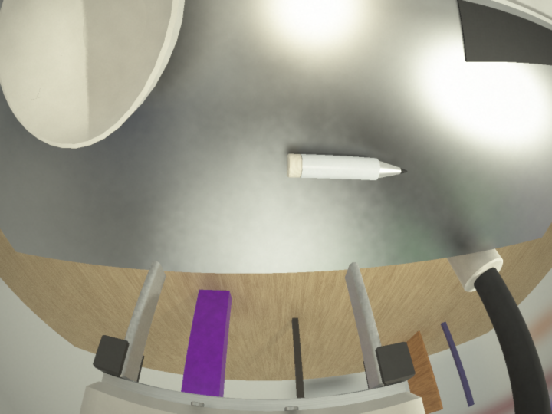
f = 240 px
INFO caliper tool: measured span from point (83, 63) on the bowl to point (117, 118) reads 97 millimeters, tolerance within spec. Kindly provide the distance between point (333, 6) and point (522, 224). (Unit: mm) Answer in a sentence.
The vector from point (333, 6) to point (522, 224) has a length of 506 millimeters.
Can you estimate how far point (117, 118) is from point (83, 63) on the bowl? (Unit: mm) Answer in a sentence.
The distance from point (83, 63) on the bowl to point (117, 118) is 97 millimeters.
